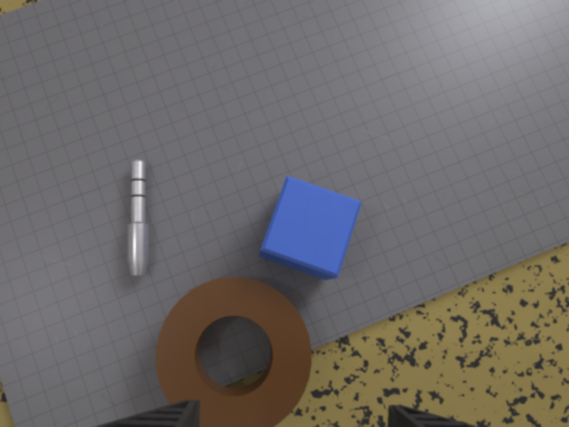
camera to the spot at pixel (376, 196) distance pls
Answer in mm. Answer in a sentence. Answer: Relative to the camera, the spot at pixel (376, 196) sits at a depth of 234 mm.
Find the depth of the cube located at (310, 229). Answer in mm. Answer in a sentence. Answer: The cube located at (310, 229) has a depth from the camera of 196 mm.
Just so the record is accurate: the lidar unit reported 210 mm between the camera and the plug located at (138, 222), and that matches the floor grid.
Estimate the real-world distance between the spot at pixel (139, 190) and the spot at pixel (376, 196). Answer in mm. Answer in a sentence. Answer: A string stretched from the spot at pixel (139, 190) to the spot at pixel (376, 196) would measure 108 mm.
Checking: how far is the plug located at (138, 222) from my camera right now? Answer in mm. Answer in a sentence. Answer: The range from the camera to the plug located at (138, 222) is 210 mm.
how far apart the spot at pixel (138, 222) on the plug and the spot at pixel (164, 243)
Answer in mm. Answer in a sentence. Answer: As the crow flies, the spot at pixel (138, 222) on the plug to the spot at pixel (164, 243) is 15 mm.
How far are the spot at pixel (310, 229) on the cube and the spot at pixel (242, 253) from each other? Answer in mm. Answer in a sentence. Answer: Measured point to point, the spot at pixel (310, 229) on the cube and the spot at pixel (242, 253) are 42 mm apart.
